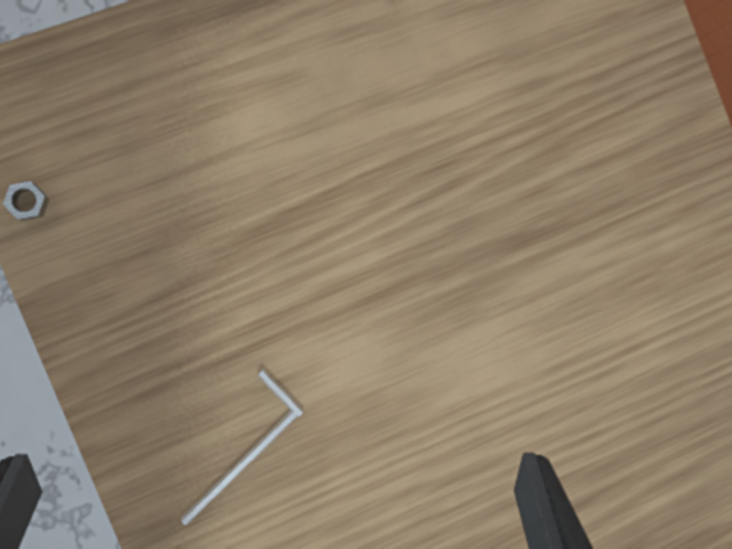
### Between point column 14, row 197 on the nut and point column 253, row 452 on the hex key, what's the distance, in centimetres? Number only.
13.2

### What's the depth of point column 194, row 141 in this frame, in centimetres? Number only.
26

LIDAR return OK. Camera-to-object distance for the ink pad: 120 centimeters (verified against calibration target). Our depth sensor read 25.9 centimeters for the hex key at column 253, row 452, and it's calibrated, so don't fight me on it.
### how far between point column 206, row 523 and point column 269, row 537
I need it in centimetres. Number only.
2.5

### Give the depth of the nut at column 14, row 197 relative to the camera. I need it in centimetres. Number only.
24.5

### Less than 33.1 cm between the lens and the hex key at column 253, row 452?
yep

